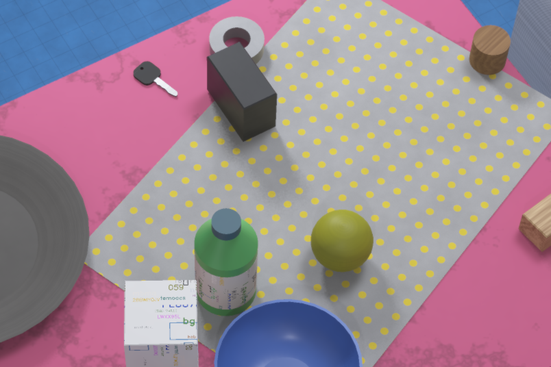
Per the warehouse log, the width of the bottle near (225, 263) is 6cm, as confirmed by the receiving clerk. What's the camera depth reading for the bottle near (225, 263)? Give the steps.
Real size ≈ 6.0 cm (from the question)
Edge pixels: (194, 262), (257, 262)
Apparent size = 257 - 194 = 63 px
Focal length ≈ 1760 px
Distance = focal length × real size / apparent size = 1760 × 6.0 / 63 = 167.6 cm
